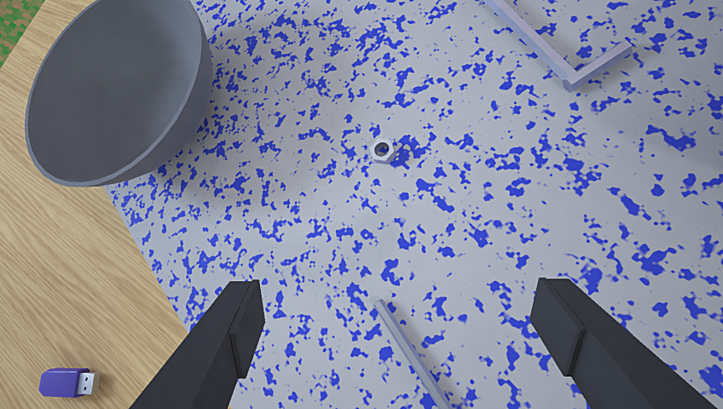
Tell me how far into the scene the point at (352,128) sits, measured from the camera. About 0.223 m from the camera.
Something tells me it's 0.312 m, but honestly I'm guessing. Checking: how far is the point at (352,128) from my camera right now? It's about 0.223 m away.
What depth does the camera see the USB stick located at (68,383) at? 0.232 m, roughly.
